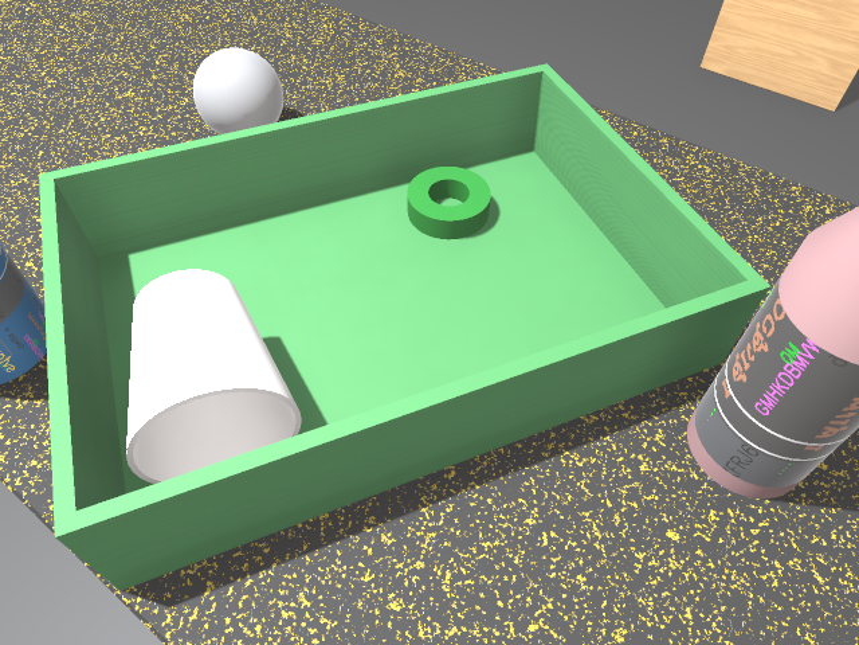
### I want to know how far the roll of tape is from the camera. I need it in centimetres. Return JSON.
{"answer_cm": 50.8}

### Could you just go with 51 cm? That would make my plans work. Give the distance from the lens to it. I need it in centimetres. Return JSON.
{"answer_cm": 50.8}

